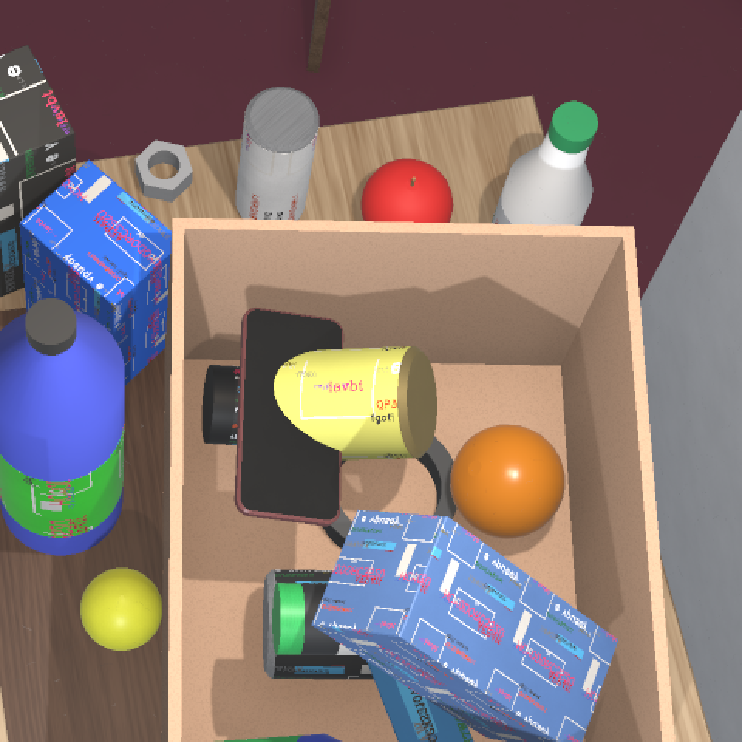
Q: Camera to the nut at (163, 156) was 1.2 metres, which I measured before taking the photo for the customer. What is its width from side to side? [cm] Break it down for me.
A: Distance from the camera ≈ 120.0 cm (given)
Opposite edges: (134, 164), (190, 176)
Apparent size = √((190 - 134)² + (176 - 164)²) = 57 px
Focal length ≈ 2240 px
Real size = distance from the camera × apparent size / focal length = 120.0 × 57 / 2240 = 3.1 cm
